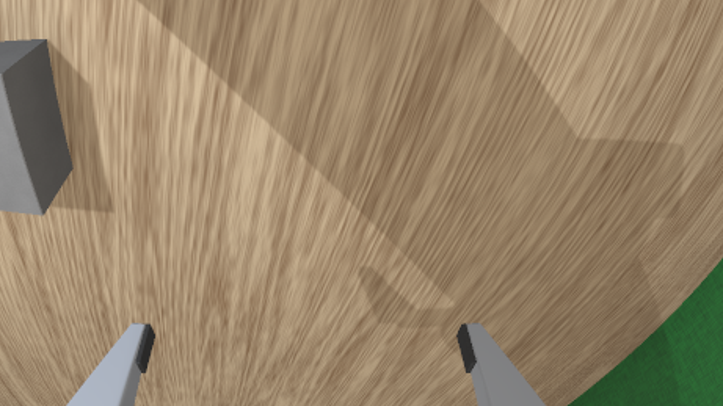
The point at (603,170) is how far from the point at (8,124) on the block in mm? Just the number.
334
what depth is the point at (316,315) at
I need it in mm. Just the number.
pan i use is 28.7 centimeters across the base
320
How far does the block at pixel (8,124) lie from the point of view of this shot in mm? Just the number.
145
